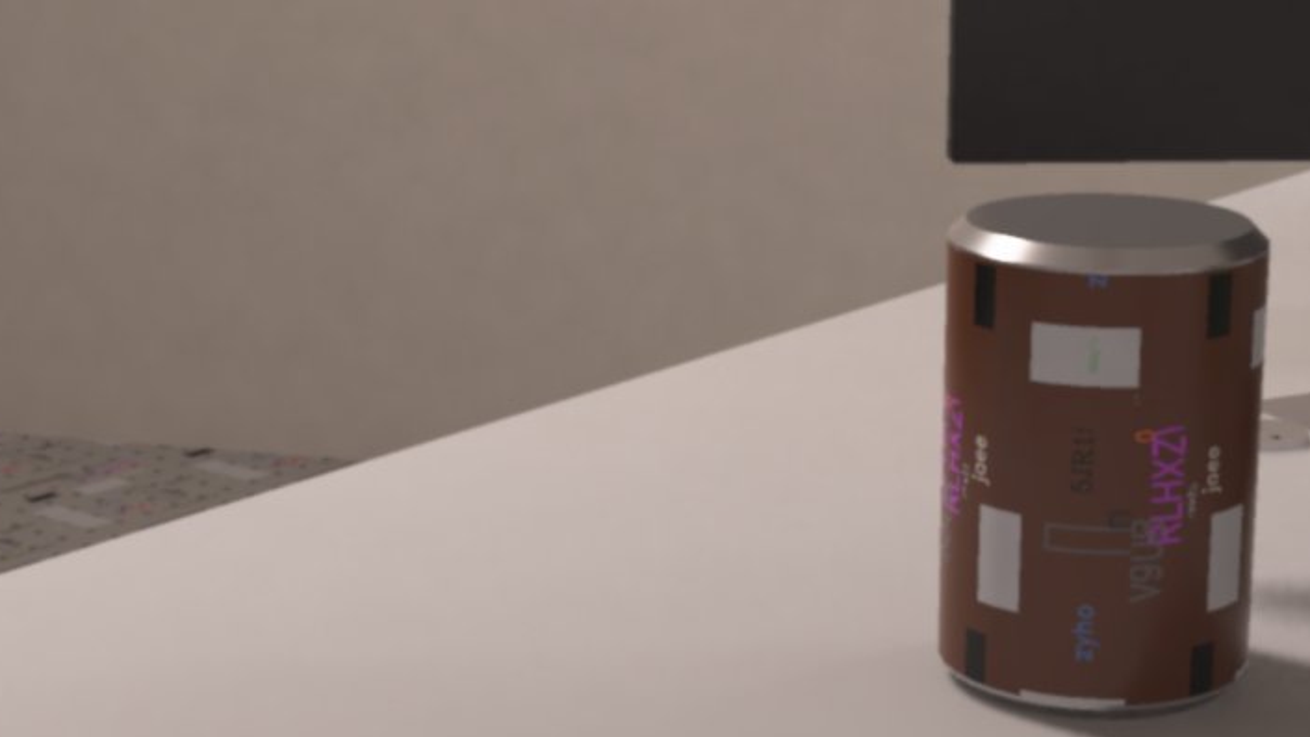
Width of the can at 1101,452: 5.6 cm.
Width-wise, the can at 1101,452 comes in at 5.6 cm.
